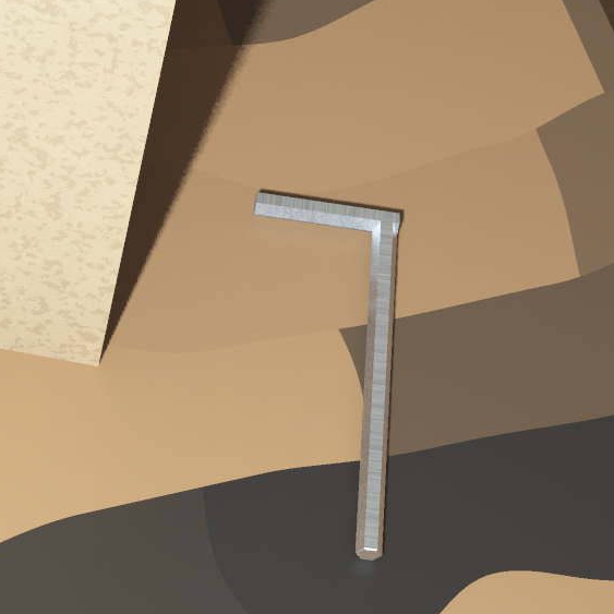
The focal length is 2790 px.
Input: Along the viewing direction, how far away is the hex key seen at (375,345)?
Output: 58.2 cm
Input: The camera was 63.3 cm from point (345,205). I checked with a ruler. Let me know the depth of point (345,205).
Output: 63.3 cm
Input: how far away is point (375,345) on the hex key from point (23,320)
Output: 7.8 cm
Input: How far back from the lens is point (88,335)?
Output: 59.5 cm
